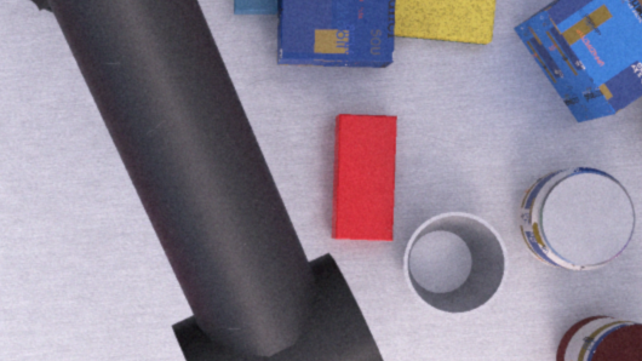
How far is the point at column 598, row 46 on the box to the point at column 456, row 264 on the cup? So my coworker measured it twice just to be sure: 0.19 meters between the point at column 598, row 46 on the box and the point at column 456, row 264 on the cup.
0.19 meters.

